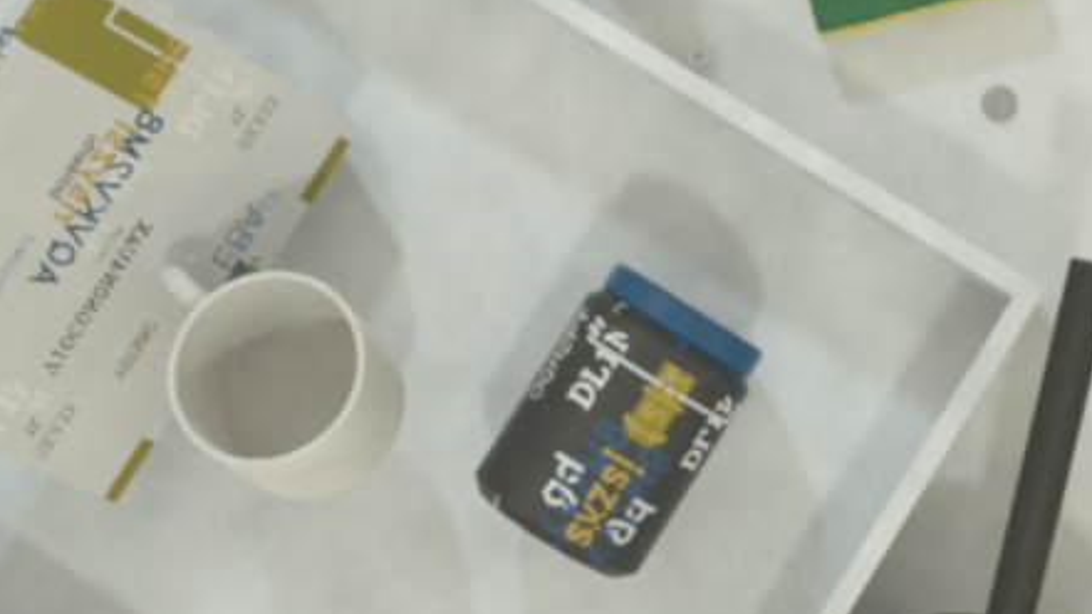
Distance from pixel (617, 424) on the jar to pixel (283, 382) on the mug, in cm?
16.8
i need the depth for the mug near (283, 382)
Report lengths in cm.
110.1
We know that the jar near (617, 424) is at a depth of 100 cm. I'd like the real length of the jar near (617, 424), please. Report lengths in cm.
11.7
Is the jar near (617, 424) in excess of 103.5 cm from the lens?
No.
